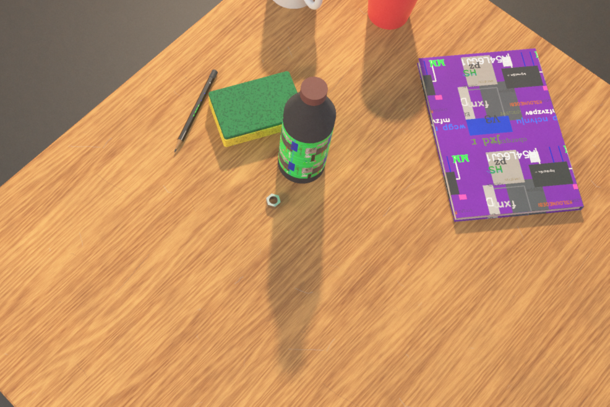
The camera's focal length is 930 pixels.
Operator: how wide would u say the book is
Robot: 16.3 centimeters
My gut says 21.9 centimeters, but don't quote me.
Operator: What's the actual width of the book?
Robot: 16.3 centimeters
